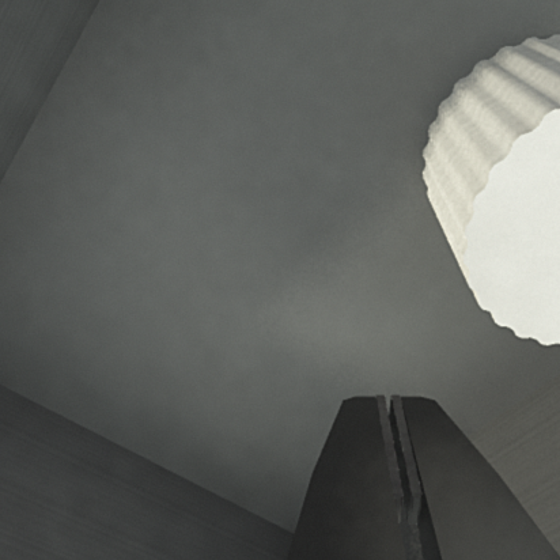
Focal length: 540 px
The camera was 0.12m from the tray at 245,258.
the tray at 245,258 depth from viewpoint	0.12m.
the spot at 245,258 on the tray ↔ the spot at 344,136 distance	0.034m.
